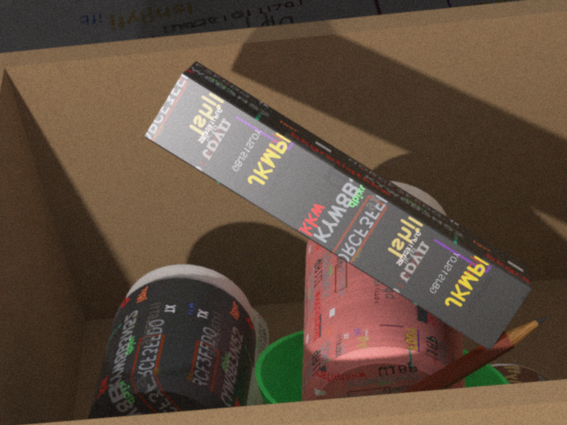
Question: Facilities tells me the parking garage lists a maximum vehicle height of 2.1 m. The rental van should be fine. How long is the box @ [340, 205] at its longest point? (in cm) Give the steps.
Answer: Distance ≈ 99.4 cm
Opposite edges: (168, 97), (515, 313)
Size in the image = sqrt((515 - 168)^2 + (313 - 97)^2) = 409 px
Focal length ≈ 1980 px
Real size = distance * size in the image / focal length = 99.4 * 409 / 1980 = 20.5 cm
